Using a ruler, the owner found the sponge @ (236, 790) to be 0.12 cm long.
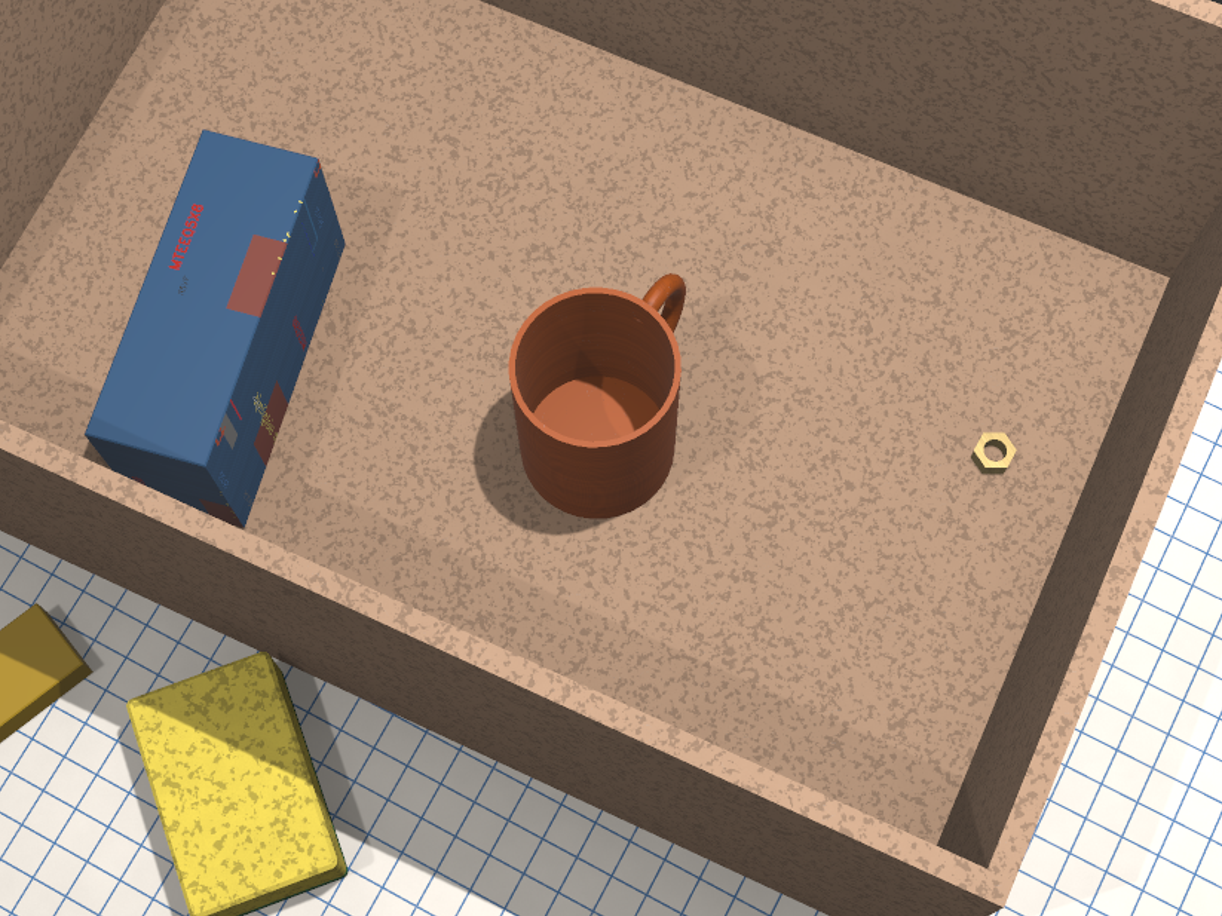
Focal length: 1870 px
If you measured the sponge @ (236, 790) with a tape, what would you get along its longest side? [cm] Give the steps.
0.12 cm can't be right, so I'll go by the picture.
Distance from the camera ≈ 89.8 cm
Edge pixels: (197, 676), (272, 903)
Apparent span = √((272 - 197)² + (903 - 676)²) = 239 px
True span = distance from the camera · apparent span / focal length = 89.8 · 239 / 1870 = 11.5 cm
